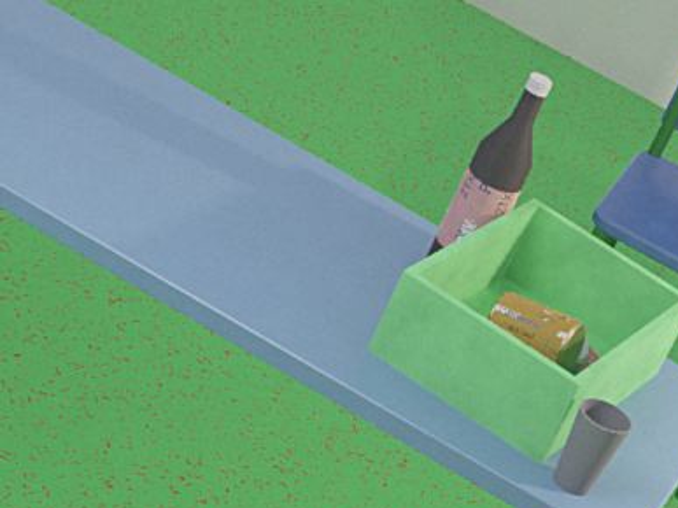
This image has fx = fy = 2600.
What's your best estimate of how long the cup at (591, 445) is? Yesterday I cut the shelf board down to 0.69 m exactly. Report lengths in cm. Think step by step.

Depth ~ 312.9 cm
Opposite edges: (558, 486), (613, 405)
Size in the image = sqrt((613 - 558)**2 + (486 - 405)**2) = 98 px
Actual size = depth * size in the image / focal length = 312.9 * 98 / 2600 = 11.8 cm
